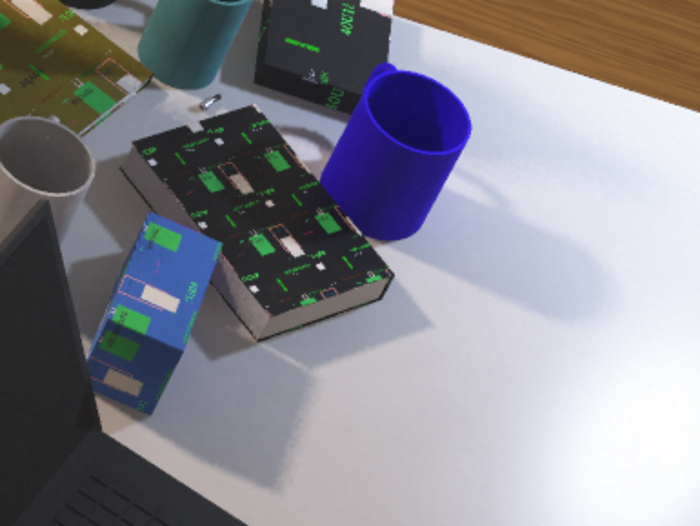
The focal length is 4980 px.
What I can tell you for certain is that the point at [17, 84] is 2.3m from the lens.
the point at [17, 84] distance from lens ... 2.3m.
